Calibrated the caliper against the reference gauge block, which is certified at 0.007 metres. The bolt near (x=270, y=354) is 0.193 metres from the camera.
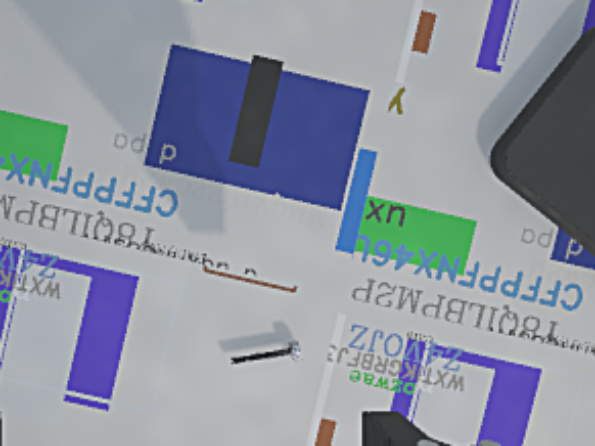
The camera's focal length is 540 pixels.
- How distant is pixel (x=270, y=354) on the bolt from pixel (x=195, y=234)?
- ~0.05 metres
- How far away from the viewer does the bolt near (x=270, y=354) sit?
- 0.193 metres
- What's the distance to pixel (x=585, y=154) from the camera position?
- ~0.207 metres
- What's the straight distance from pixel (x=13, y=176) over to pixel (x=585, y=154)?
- ~0.197 metres
